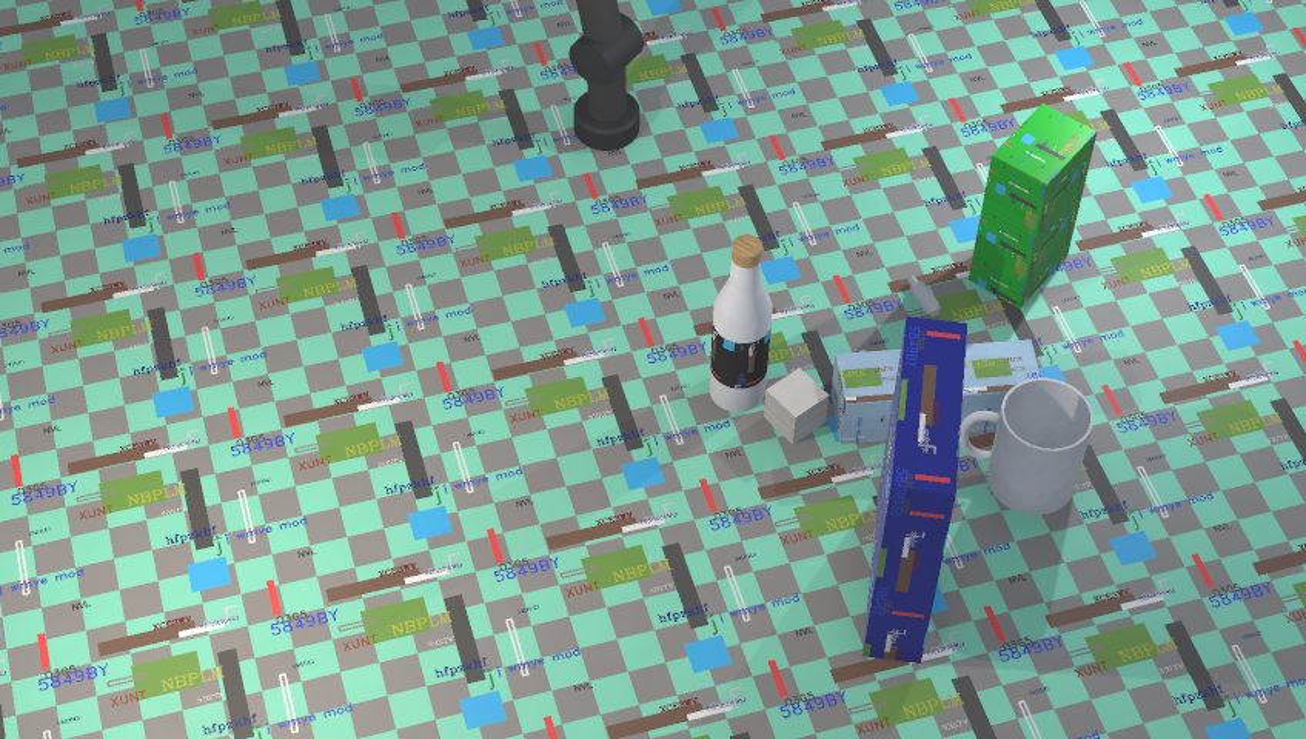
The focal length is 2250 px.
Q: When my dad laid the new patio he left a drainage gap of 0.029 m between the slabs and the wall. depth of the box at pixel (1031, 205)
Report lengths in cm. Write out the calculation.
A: True size ≈ 22.3 cm
Opposite edges: (1006, 301), (1053, 108)
Apparent size = √((1053 − 1006)² + (301 − 108)²) = 199 px
Distance from the camera = focal length × true size ÷ apparent size = 2250 × 22.3 ÷ 199 = 252.1 cm
